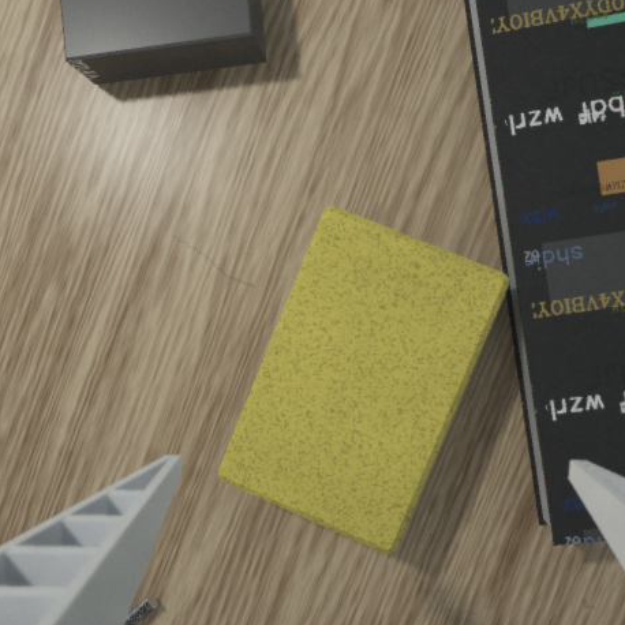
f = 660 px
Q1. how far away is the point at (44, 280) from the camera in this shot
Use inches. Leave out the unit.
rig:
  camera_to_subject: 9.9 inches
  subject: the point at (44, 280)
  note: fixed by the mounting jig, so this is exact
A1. 9.9

